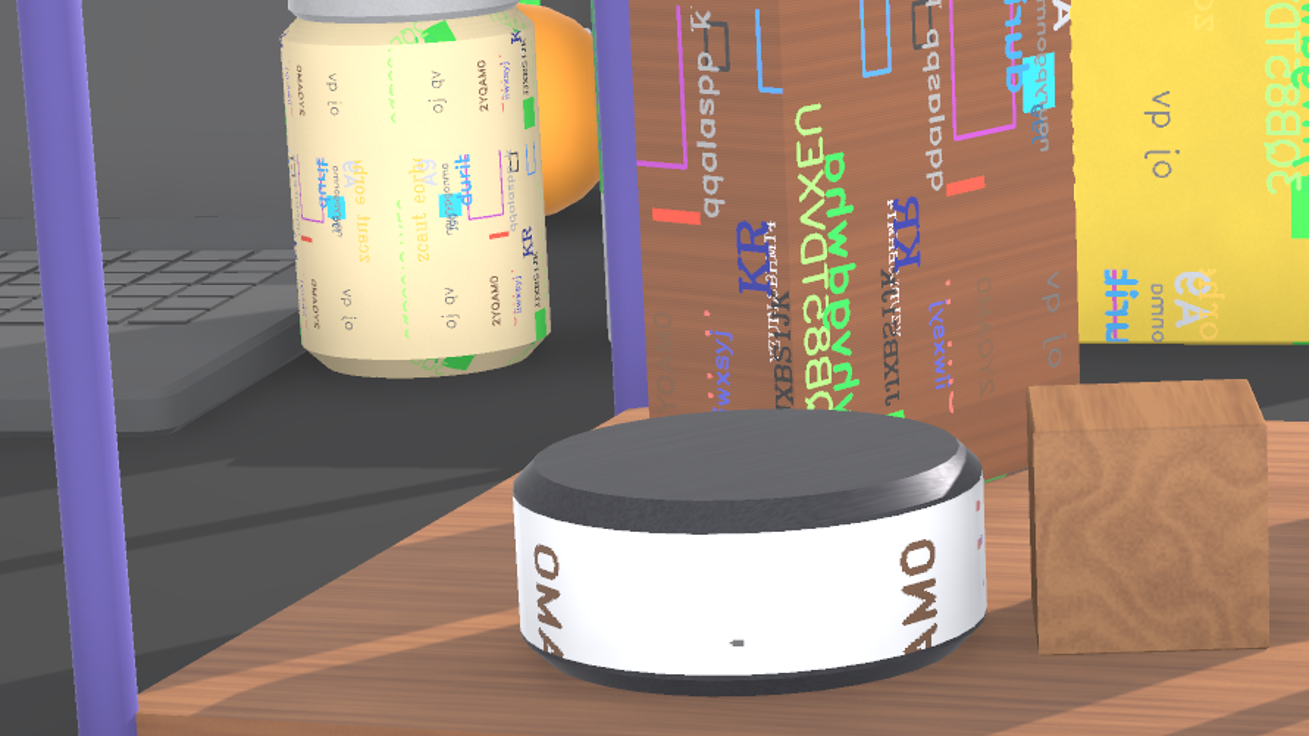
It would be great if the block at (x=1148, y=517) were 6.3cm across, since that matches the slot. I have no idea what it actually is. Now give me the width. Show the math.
Distance ≈ 73.2 cm
Edge pixels: (1030, 520), (1267, 513)
Span in pixels = √((1267 - 1030)² + (520 - 513)²) = 237 px
Focal length ≈ 4150 px
Physical span = distance · span in pixels / focal length = 73.2 · 237 / 4150 = 4.2 cm
